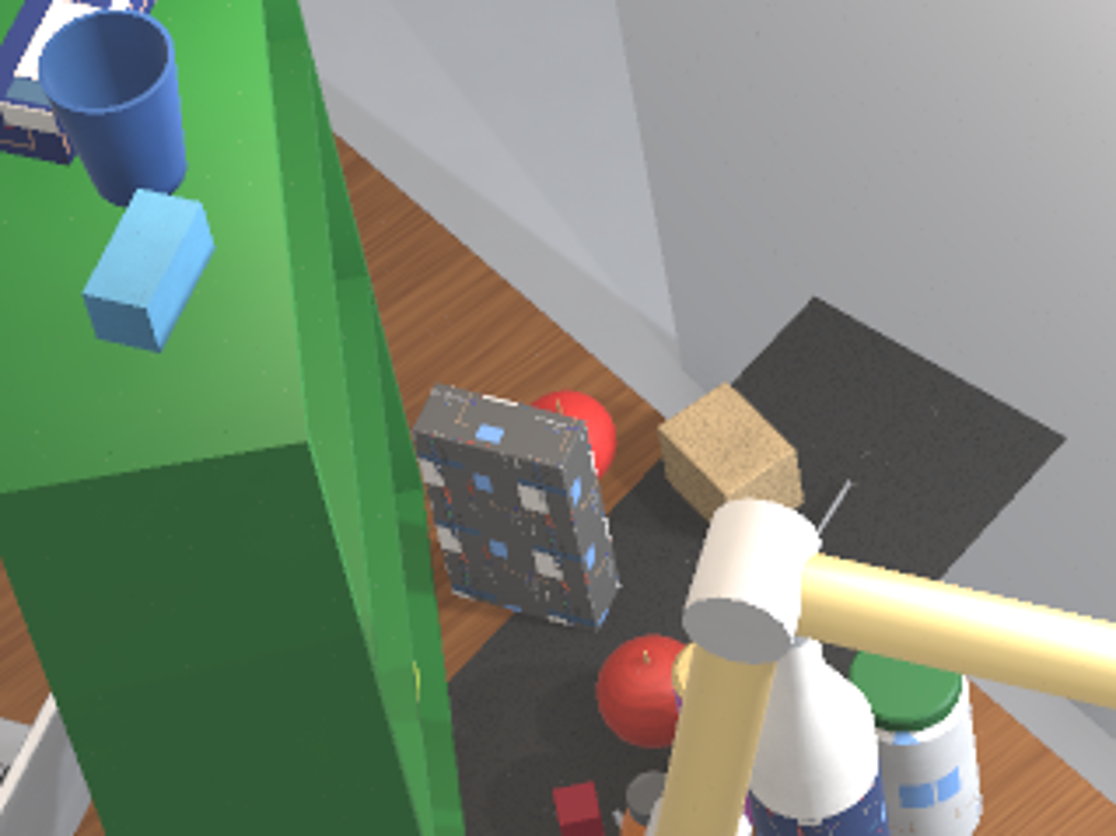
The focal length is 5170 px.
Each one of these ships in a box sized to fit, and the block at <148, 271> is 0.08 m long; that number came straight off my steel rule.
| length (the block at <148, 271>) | 0.08 m |
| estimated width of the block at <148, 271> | 0.05 m |
